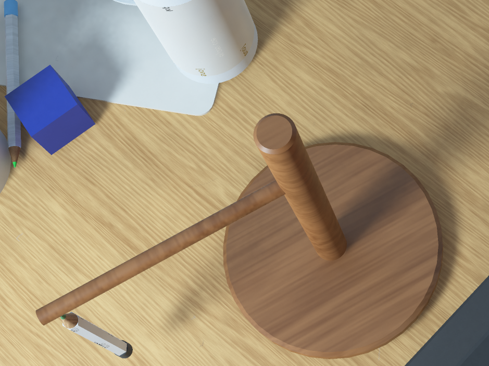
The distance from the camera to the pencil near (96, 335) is 691 millimeters.
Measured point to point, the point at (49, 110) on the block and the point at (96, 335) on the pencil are 203 millimeters apart.
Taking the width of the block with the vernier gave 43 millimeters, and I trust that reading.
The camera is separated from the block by 813 millimeters.
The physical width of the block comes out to 43 millimeters.
